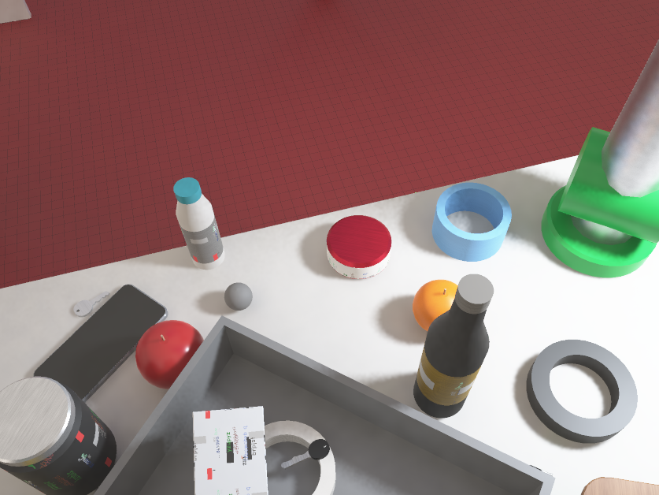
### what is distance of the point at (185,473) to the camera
644 mm.

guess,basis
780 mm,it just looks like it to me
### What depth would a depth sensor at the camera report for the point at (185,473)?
644 mm.

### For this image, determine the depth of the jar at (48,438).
537 mm.

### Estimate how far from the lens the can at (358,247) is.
774 mm.

